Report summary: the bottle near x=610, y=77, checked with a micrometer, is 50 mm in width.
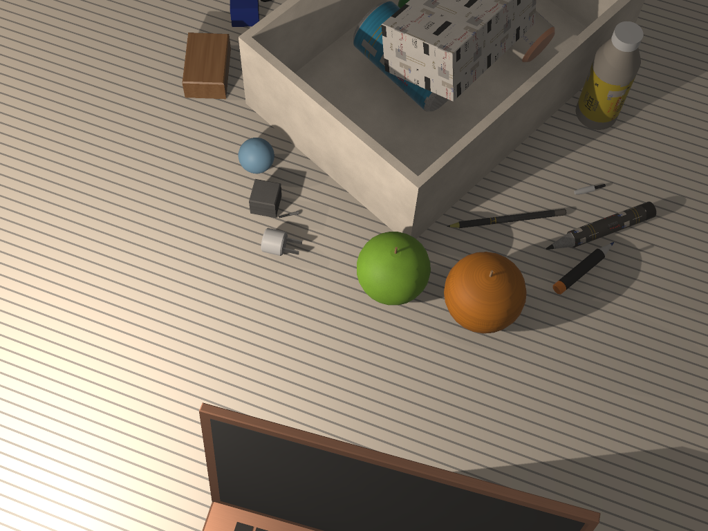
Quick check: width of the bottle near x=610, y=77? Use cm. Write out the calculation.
Actual span ≈ 5.0 cm (from the question)
No estimate is needed, so the answer is 5.0 cm.
